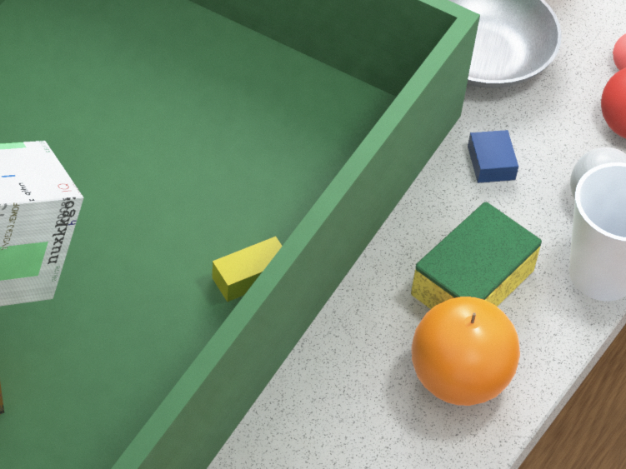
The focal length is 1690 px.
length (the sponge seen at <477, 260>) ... 9 cm
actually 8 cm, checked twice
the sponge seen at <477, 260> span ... 8 cm
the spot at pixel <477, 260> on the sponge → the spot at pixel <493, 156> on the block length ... 11 cm
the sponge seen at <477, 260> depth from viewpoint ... 107 cm
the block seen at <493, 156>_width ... 3 cm
